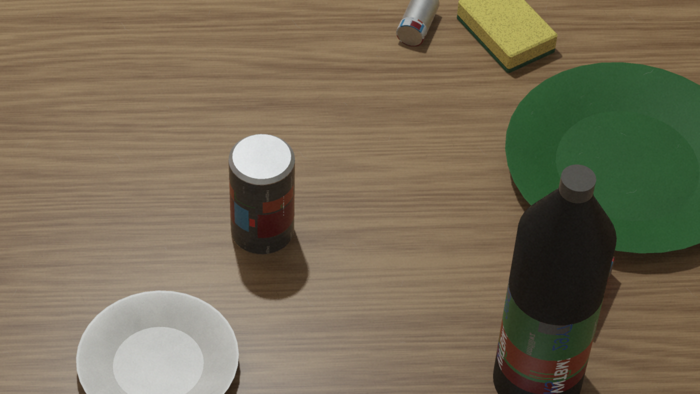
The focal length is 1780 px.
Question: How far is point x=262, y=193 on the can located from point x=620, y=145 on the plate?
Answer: 1.4 ft.

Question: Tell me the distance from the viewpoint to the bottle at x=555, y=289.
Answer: 5.2 ft.

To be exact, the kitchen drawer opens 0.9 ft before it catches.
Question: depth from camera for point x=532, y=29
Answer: 6.6 ft.

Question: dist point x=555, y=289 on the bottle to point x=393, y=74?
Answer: 1.7 ft.

